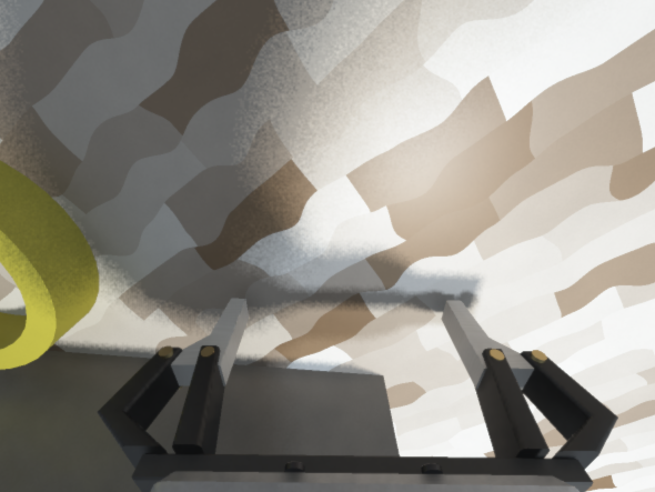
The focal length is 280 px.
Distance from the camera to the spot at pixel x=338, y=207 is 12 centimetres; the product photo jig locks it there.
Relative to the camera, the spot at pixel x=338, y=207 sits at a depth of 12 centimetres.
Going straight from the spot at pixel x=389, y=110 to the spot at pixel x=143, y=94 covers 8.9 centimetres.
